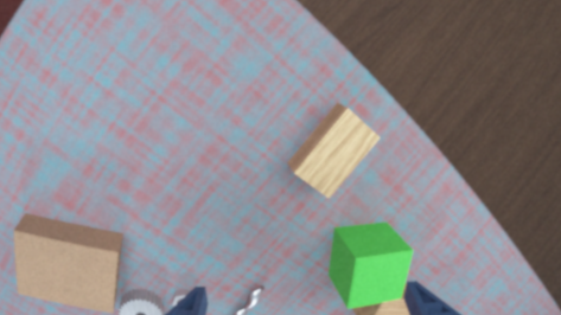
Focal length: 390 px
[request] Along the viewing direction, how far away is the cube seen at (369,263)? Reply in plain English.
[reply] The distance from the camera to the cube seen at (369,263) is 26.8 cm.
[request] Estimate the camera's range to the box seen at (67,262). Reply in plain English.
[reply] Along the camera's viewing axis, the box seen at (67,262) is 23.6 cm out.
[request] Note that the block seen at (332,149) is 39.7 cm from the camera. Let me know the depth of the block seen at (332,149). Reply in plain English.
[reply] The block seen at (332,149) sits 39.7 cm from the camera.
